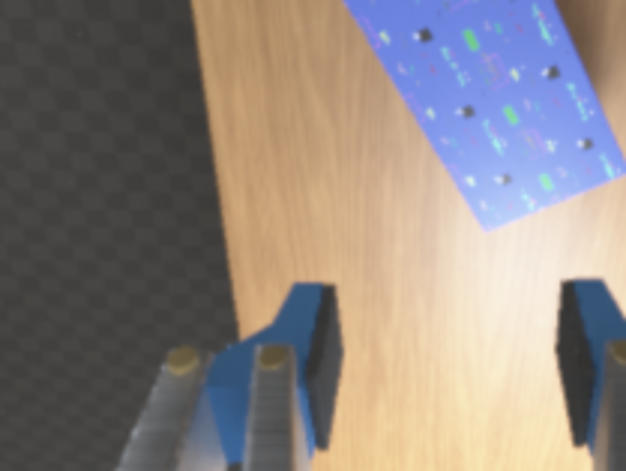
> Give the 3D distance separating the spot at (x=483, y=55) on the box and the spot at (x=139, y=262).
They're about 123.6 centimetres apart.
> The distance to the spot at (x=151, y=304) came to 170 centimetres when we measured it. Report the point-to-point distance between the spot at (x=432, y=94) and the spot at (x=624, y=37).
It comes to 15.7 centimetres.
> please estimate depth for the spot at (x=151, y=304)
170 centimetres, going by the figure you gave.
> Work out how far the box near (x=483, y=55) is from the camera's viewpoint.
36 centimetres from the camera.
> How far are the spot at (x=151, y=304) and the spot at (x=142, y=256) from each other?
It comes to 14.4 centimetres.
